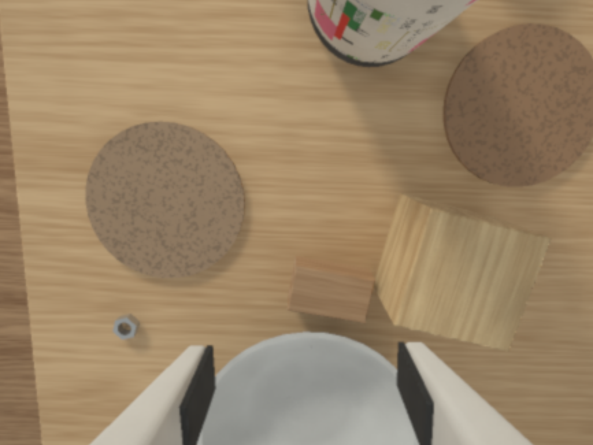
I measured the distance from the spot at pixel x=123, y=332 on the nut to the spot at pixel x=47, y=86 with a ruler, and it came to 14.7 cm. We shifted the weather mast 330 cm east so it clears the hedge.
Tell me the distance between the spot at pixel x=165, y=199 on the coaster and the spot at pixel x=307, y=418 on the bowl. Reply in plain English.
It comes to 16.4 cm.

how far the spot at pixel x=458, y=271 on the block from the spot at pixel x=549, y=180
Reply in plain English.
10 cm

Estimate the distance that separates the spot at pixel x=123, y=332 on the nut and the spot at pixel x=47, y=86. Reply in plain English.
I get 14.7 cm.

